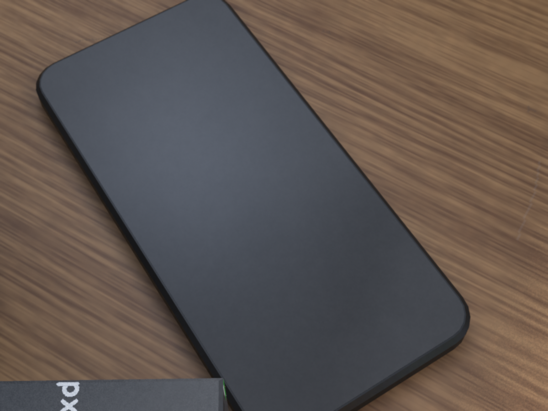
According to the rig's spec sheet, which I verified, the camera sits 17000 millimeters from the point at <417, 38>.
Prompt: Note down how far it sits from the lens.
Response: It looks closer to 333 millimeters, so I'd double-check that 17000 millimeters.

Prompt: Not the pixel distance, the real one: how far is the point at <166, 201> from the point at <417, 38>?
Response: 109 millimeters.

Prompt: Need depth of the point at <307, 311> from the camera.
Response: 274 millimeters.

